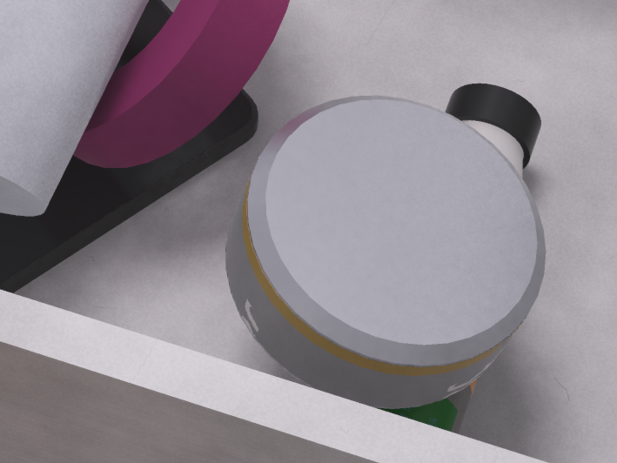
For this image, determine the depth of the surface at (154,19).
~27.3 inches
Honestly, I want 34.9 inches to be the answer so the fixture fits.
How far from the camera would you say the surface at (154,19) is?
~27.3 inches
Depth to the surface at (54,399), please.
~20.8 inches
